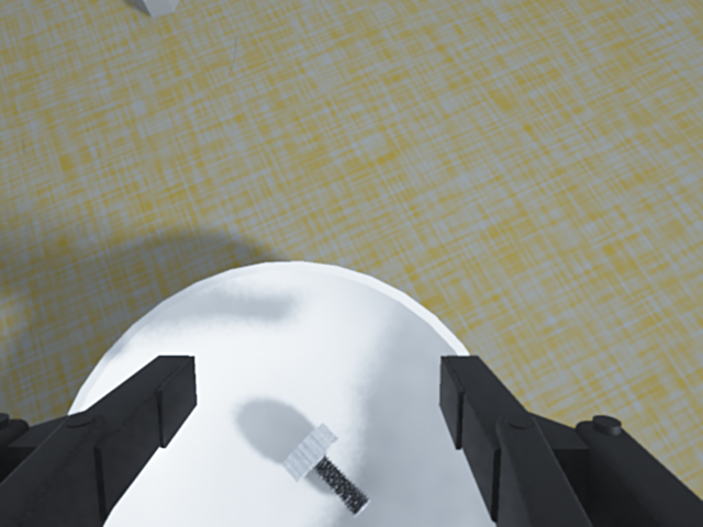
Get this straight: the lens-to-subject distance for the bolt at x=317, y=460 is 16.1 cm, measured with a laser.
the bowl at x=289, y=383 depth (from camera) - 18.3 cm
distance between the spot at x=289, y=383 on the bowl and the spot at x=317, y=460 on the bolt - 3.2 cm
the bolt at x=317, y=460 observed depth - 16.1 cm
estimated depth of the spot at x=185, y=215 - 21.2 cm
